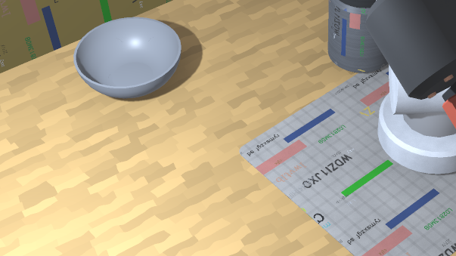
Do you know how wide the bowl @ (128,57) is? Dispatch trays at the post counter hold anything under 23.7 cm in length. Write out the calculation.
Depth ≈ 103.3 cm
Opposite edges: (73, 57), (180, 57)
Span in pixels = 180 − 73 = 107 px
Focal length ≈ 860 px
Actual span = depth × span in pixels / focal length = 103.3 × 107 / 860 = 12.9 cm
